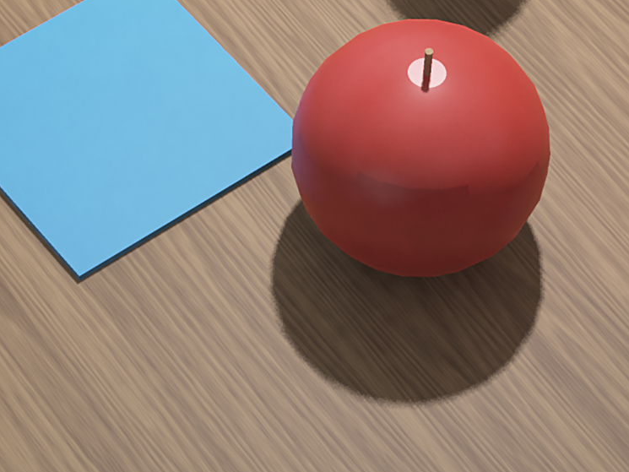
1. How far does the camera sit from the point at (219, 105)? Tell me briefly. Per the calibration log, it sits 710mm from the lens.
Measured from the camera, the point at (219, 105) is 710mm away.
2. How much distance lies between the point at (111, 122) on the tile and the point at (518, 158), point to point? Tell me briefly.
Between the point at (111, 122) on the tile and the point at (518, 158), the distance is 110mm.
